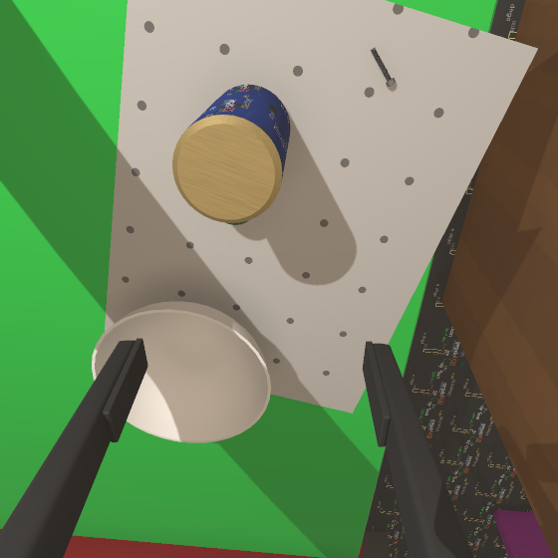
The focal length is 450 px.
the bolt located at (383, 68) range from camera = 336 mm
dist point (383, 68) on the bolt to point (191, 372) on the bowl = 361 mm
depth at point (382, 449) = 564 mm
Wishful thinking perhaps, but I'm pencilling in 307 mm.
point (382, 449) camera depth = 564 mm
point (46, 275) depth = 459 mm
